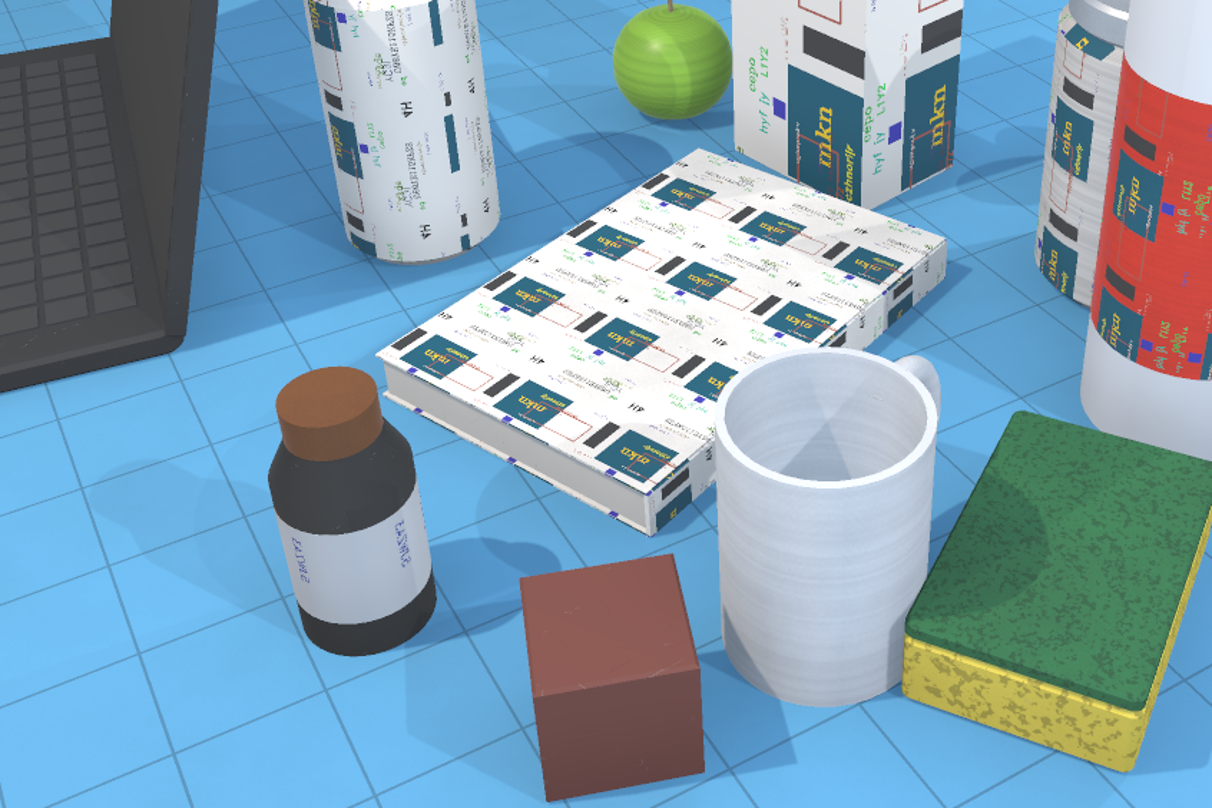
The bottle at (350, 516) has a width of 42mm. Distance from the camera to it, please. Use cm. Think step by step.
Actual size = 4.2 cm, as given
Edges: (278, 525), (418, 497)
Size in the image = √((418 − 278)² + (525 − 497)²) = 143 px
Focal length ≈ 1540 px
Distance from the camera = focal length × actual size / size in the image = 1540 × 4.2 / 143 = 45.2 cm
